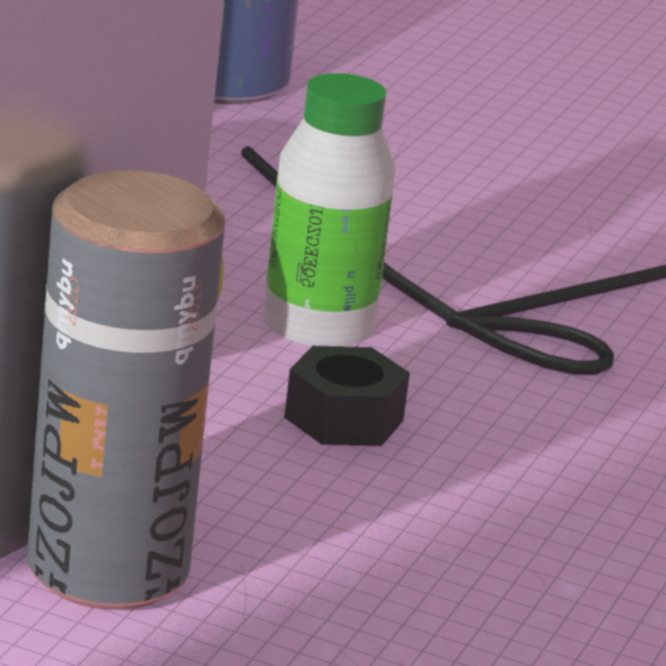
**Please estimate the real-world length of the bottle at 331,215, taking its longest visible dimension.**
104 mm

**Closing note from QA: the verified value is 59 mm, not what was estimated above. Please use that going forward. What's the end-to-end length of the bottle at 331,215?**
59 mm

